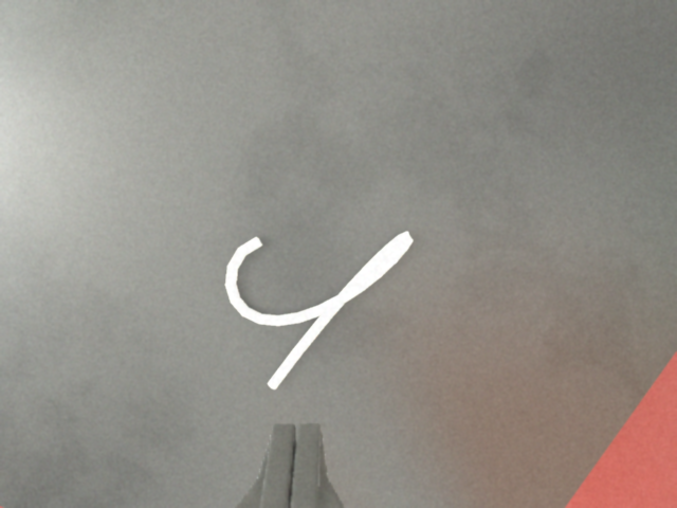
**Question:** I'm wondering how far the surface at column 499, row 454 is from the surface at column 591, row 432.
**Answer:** 70 mm

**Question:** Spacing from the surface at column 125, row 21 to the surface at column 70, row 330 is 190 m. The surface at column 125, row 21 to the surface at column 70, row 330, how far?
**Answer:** I think there's been a mix-up: it looks like 190 mm, not 190 m.

